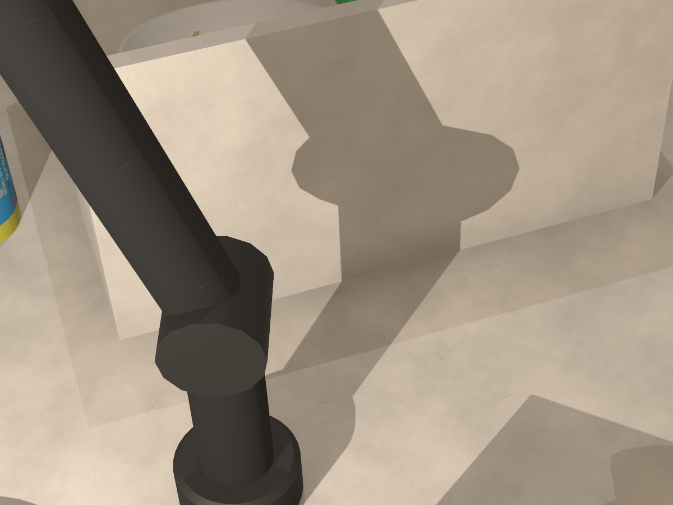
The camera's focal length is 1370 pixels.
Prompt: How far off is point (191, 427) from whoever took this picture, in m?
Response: 0.87 m.

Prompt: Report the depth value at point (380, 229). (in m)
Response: 0.936 m.

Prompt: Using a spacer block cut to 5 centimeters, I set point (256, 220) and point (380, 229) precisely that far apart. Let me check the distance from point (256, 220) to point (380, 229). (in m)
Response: 0.05 m.

